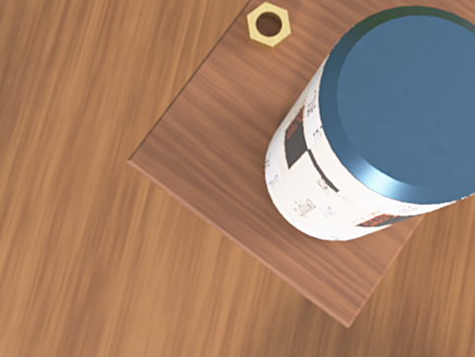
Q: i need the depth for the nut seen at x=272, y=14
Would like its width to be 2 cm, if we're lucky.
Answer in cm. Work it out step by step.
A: True span ≈ 1.8 cm
Edges: (247, 18), (288, 35)
Span in the image = sqrt((288 - 247)^2 + (35 - 18)^2) = 44 px
Focal length ≈ 960 px
Depth = focal length * true span / span in the image = 960 * 1.8 / 44 = 39.3 cm
